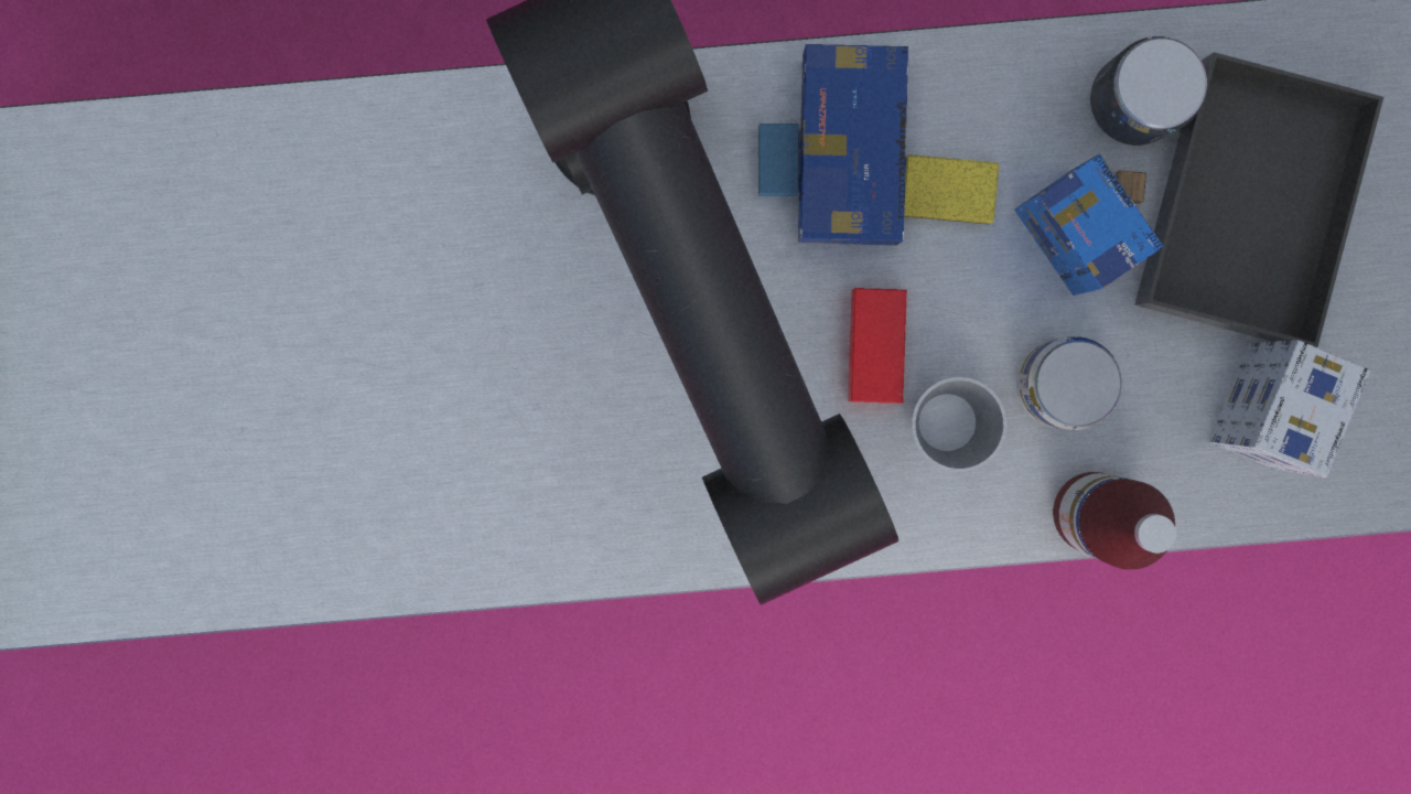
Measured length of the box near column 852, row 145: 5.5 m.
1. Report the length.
Roughly 0.18 m. The 5.5 m figure must have the wrong number or unit.
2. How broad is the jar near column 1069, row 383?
0.1 m
